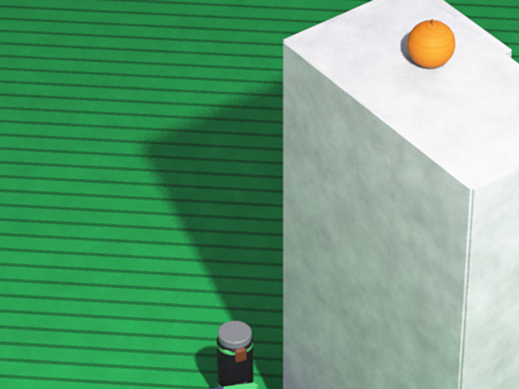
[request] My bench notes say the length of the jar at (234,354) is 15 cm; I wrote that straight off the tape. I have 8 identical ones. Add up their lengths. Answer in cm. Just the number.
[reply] 120
